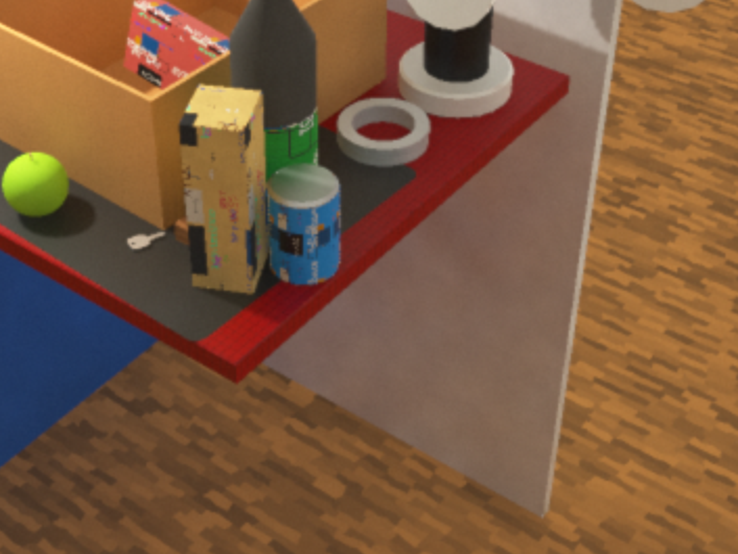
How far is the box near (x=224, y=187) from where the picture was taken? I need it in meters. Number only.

1.33

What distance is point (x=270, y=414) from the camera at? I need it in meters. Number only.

2.58

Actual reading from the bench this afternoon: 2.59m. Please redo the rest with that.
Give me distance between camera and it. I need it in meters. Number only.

2.59

